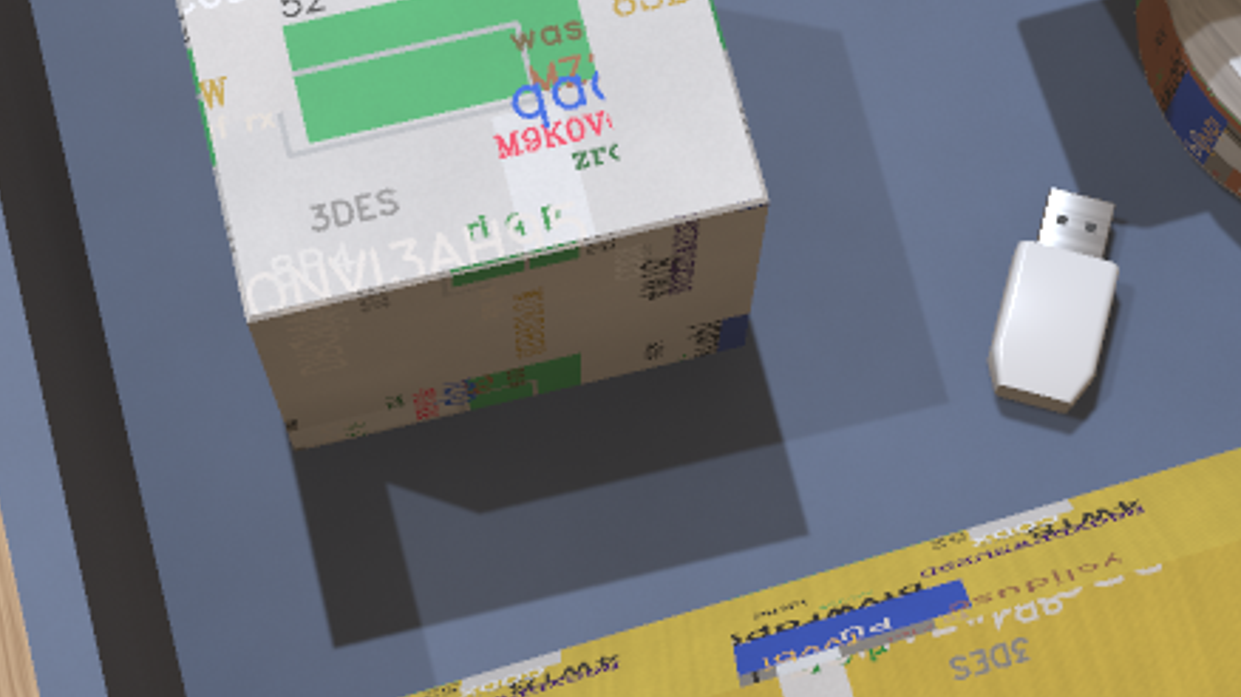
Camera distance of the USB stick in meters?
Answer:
Approx. 0.526 m
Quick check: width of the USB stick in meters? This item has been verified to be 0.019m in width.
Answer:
0.019 m
